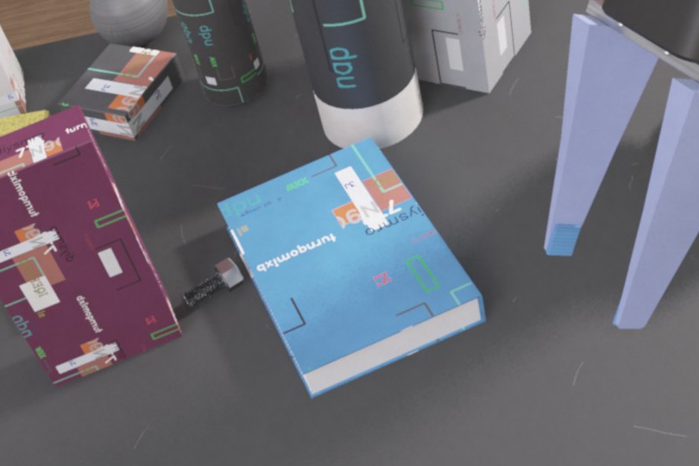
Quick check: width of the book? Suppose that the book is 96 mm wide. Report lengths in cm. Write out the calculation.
Actual size = 9.6 cm (your figure)
Answer: 9.6 cm
